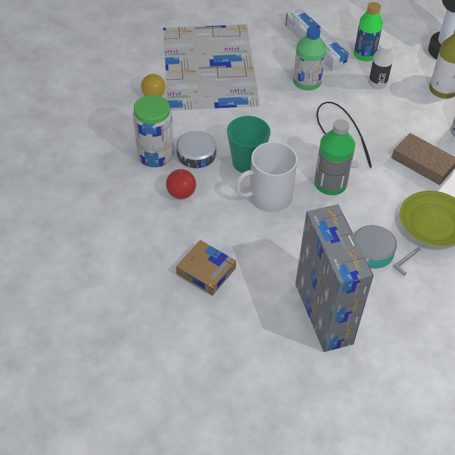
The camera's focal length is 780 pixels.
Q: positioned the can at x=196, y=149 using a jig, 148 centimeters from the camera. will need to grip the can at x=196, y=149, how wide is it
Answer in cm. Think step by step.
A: Distance from the camera ≈ 148.0 cm, as given
Edges: (176, 149), (216, 149)
Apparent size = 216 − 176 = 40 px
Real size = distance from the camera × apparent size / focal length = 148.0 × 40 / 780 = 7.6 cm
